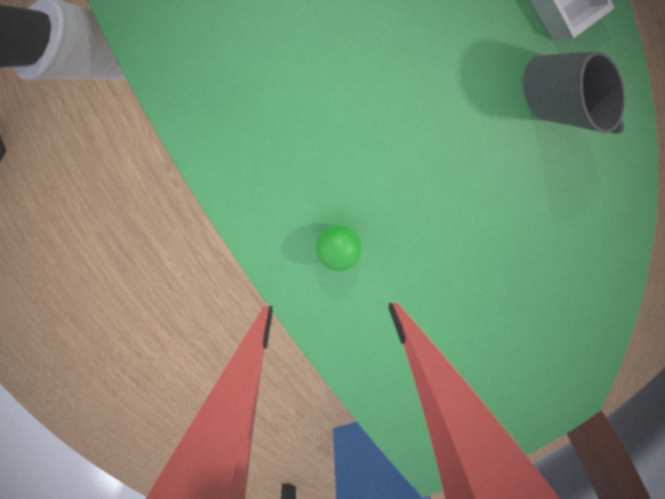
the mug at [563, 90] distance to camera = 6.9 inches
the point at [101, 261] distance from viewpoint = 45.7 inches
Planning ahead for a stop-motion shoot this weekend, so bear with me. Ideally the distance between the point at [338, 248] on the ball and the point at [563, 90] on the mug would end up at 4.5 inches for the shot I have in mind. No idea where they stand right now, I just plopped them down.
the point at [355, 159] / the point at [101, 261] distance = 56.8 inches
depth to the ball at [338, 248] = 9.7 inches
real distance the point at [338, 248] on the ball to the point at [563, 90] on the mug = 9.2 inches
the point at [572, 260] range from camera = 12.4 inches
